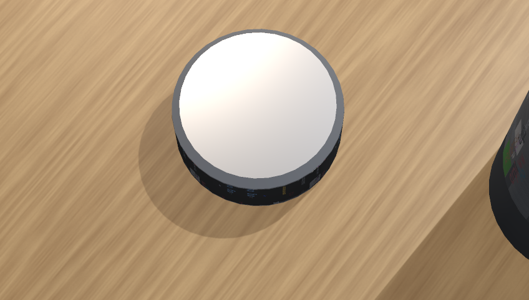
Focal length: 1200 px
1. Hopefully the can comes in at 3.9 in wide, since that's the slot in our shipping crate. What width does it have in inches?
3.3
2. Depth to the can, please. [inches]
23
